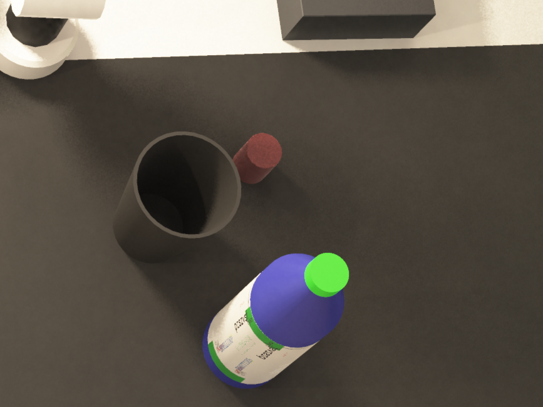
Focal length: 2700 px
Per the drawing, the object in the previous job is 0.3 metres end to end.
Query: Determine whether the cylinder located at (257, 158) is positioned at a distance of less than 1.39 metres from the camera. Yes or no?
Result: no
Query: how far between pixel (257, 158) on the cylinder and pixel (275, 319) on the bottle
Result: 0.21 metres
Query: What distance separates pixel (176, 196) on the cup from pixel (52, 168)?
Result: 0.1 metres
